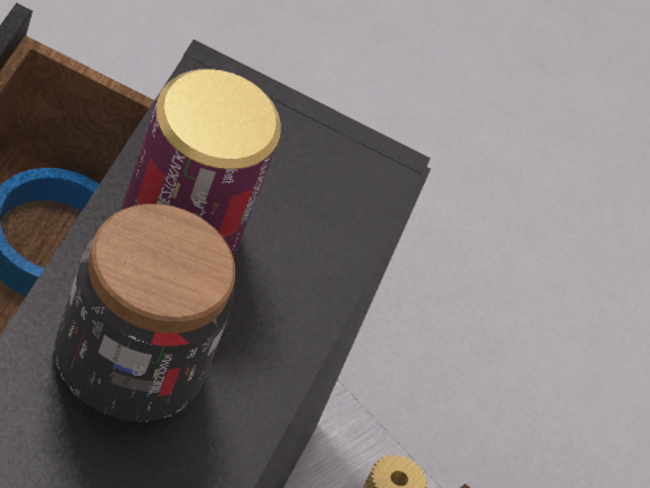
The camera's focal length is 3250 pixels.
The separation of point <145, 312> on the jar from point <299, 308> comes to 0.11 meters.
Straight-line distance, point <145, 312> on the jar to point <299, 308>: 0.11 meters.
